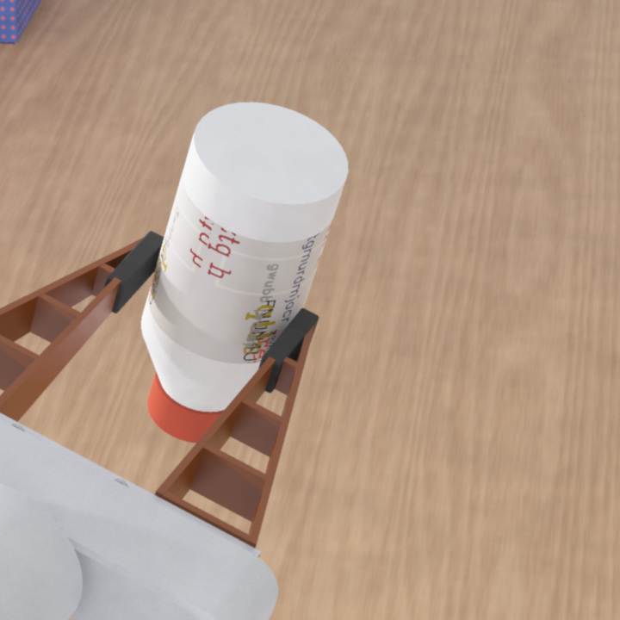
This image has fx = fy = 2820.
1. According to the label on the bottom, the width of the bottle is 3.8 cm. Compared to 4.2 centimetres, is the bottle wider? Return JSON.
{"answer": false}
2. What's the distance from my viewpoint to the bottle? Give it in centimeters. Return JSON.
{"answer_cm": 68.2}
